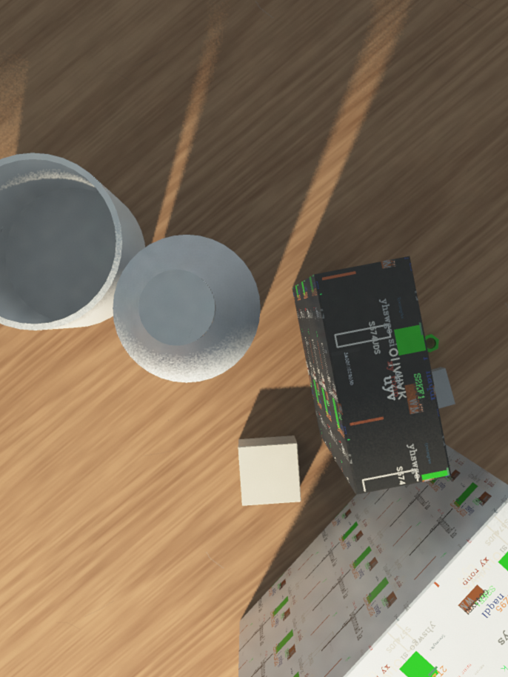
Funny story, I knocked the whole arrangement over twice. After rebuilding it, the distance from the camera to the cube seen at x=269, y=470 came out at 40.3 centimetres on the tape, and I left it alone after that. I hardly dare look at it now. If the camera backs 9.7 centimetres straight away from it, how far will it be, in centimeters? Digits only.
50
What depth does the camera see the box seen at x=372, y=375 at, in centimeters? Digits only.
28.5
